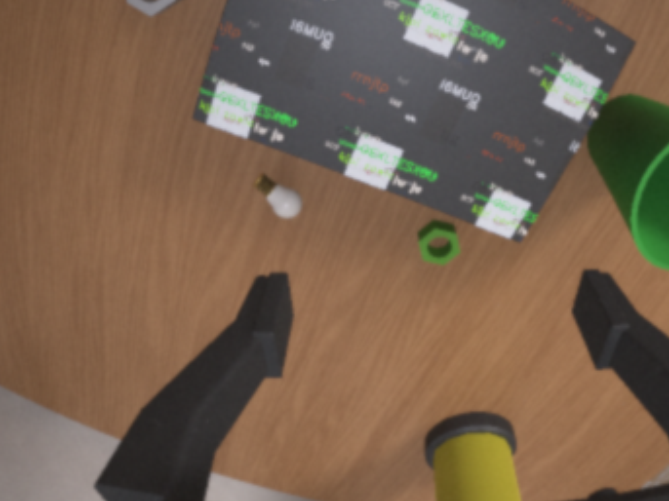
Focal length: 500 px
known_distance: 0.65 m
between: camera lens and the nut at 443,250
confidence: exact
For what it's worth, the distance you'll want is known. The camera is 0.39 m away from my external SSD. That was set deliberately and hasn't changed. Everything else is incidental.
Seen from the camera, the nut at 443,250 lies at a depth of 0.65 m.
